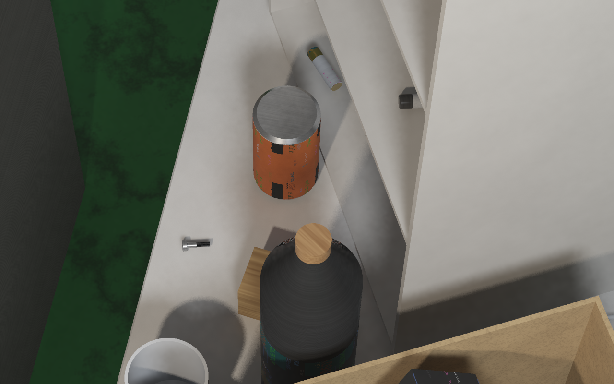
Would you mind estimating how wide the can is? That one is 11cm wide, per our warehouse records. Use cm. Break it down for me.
Actual size ≈ 11.0 cm, as given
There's nothing to calculate: the width is 11.0 cm.
